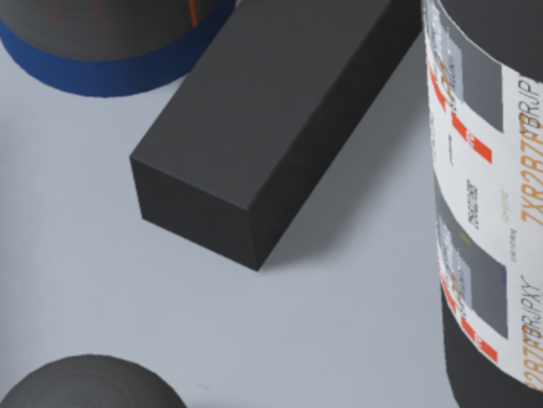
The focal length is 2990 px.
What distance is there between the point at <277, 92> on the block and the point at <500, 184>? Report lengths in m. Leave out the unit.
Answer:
0.127
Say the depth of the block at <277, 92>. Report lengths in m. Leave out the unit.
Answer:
0.681
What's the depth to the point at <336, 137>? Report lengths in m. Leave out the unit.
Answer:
0.697
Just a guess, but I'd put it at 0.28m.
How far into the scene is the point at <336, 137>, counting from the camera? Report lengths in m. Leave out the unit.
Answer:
0.697
